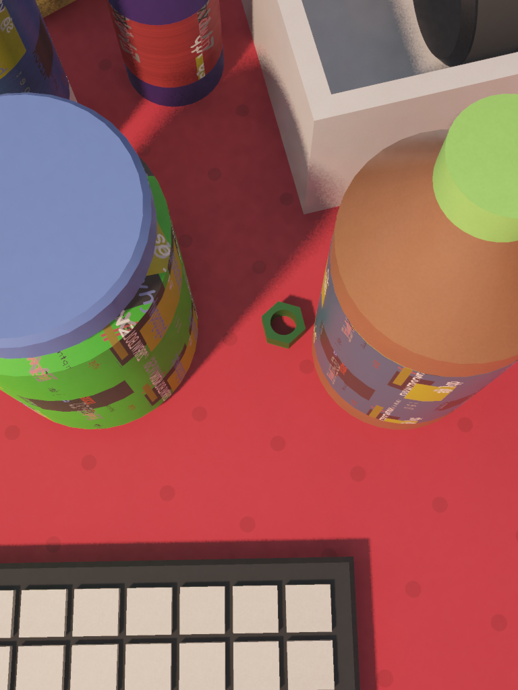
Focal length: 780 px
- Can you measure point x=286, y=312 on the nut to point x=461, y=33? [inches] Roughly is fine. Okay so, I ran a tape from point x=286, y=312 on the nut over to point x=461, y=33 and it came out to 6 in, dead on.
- That's given as 6 in.
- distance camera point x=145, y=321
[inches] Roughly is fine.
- 10 in from the camera.
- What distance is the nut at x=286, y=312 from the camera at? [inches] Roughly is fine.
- The depth is 15 in.
